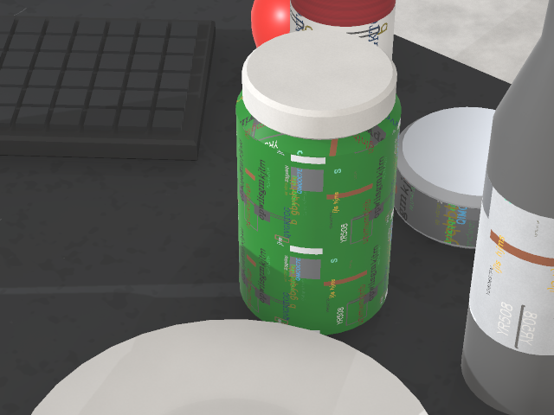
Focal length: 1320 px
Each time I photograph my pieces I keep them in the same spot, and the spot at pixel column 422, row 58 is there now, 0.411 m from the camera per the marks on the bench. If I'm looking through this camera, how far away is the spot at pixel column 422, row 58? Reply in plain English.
According to the information above, 0.411 m.
